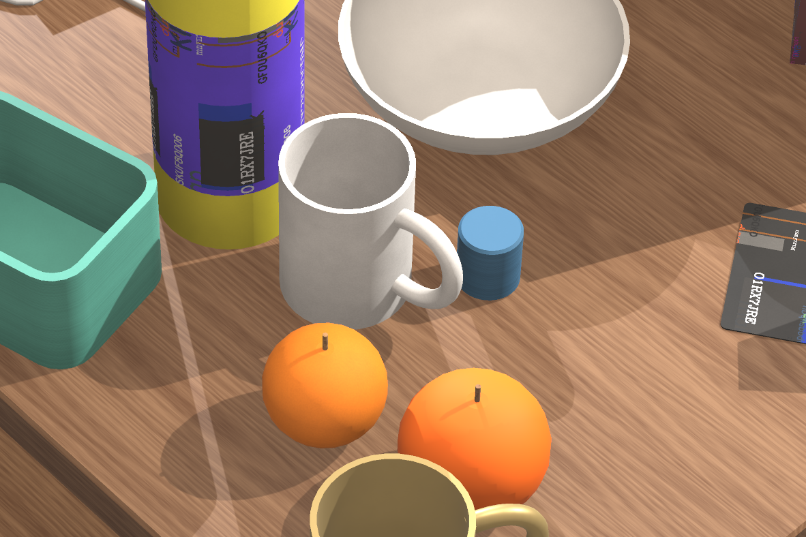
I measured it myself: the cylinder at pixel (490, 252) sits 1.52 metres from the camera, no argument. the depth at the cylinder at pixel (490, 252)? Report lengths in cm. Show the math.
Depth = 152.0 cm (your figure)
So the depth is 152.0 cm.
